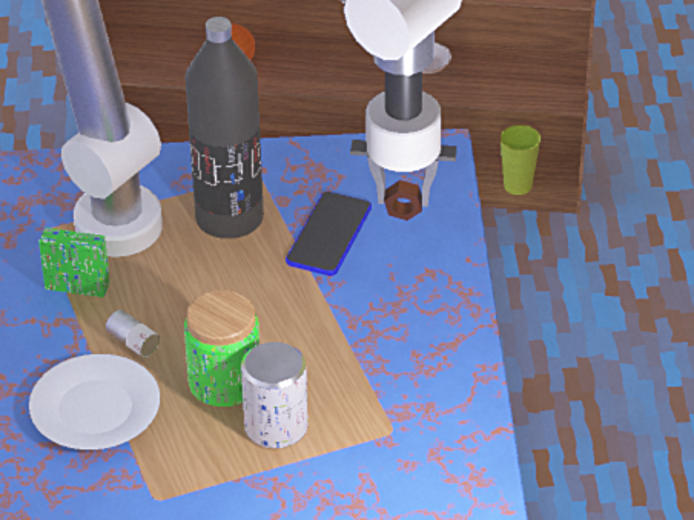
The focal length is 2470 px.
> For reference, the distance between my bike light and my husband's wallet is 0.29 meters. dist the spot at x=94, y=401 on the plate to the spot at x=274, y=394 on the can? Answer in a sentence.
My estimate is 0.25 meters.
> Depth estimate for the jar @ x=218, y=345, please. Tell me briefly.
Looks like 2.85 meters.
